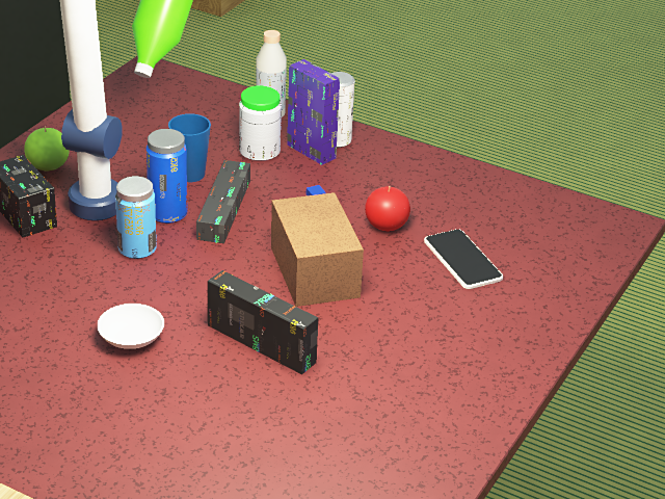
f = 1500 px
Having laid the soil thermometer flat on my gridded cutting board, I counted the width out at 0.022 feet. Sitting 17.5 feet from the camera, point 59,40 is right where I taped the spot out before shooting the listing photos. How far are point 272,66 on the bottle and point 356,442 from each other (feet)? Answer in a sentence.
I get 4 feet.
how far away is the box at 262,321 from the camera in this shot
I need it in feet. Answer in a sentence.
The depth is 9.8 feet.
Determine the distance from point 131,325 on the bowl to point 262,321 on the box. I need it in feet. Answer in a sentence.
It comes to 1 foot.
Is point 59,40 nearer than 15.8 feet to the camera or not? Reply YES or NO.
NO.
